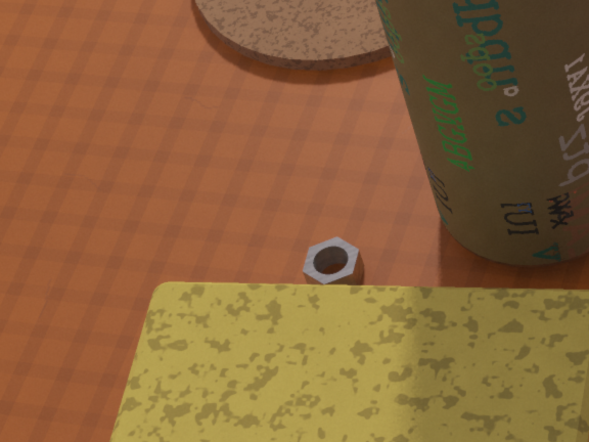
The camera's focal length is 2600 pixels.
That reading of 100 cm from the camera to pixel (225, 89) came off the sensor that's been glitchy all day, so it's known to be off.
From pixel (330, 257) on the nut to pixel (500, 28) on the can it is 10.2 cm.
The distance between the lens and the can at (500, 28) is 56.1 cm.
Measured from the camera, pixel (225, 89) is 69.1 cm away.
